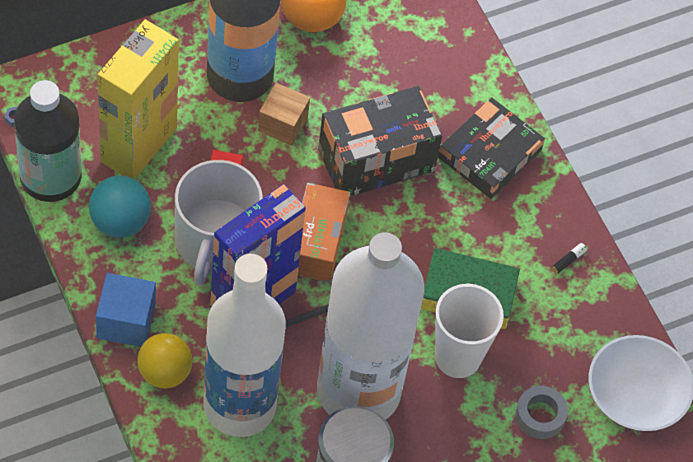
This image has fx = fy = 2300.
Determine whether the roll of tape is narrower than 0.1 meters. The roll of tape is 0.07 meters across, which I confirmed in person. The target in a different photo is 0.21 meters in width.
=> Yes
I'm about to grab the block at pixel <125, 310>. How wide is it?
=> About 0.08 meters
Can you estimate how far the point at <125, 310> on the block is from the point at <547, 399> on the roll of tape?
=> About 0.62 meters
